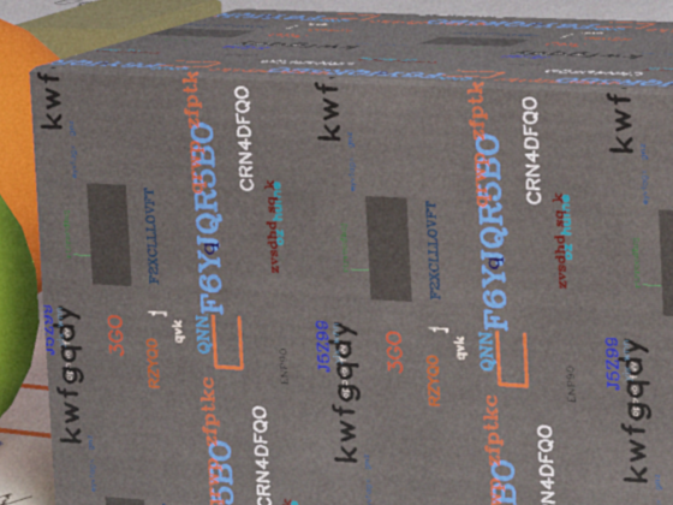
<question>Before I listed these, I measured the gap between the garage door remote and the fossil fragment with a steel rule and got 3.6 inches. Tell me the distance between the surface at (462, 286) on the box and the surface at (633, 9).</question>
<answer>Roughly 24.4 inches.</answer>
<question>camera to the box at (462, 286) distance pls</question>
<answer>About 39.3 inches.</answer>
